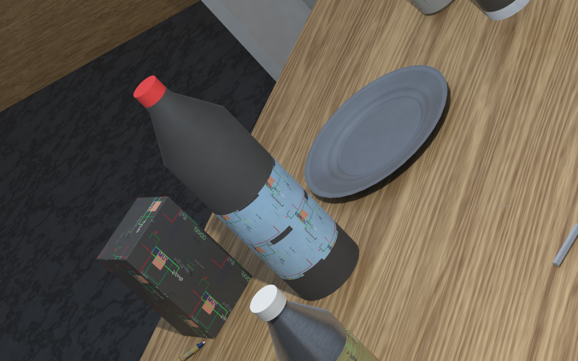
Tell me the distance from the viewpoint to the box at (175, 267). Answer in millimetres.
It's 1397 mm away.
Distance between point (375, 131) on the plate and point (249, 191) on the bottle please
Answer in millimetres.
I get 293 mm.
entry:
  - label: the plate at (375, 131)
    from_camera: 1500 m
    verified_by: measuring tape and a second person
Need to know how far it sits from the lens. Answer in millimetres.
It looks closer to 1500 mm, so I'd double-check that 1500 m.
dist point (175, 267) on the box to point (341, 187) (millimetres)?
221 mm or so.
